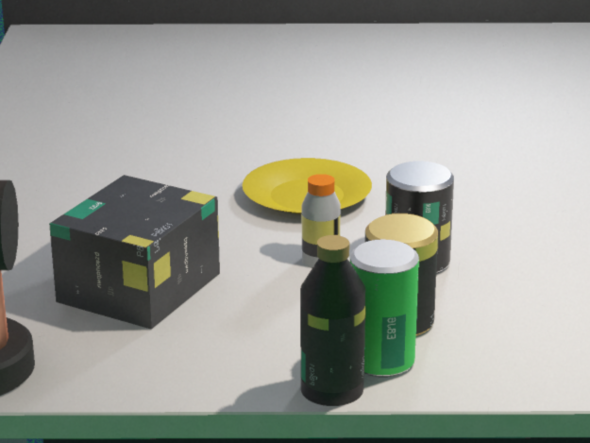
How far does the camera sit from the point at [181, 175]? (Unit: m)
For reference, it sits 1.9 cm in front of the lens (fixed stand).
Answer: That 1.9 cm doesn't fit this picture. I'd estimate 1.91 metres.
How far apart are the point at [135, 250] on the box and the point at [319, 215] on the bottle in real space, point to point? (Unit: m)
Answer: 0.23 metres
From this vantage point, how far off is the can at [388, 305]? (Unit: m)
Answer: 1.44 metres
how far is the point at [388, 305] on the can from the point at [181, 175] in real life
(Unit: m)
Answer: 0.54 metres
